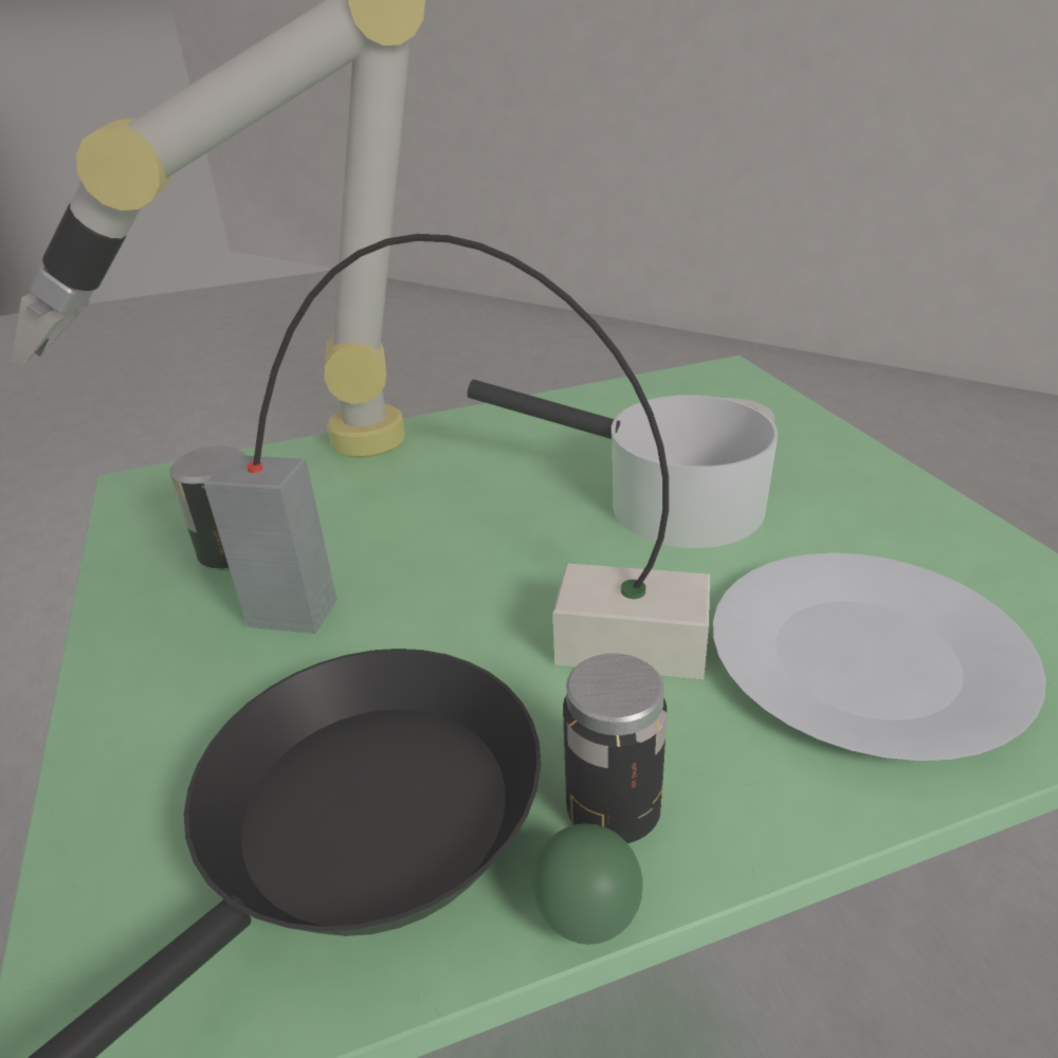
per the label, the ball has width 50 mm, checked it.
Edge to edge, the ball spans 50 mm.
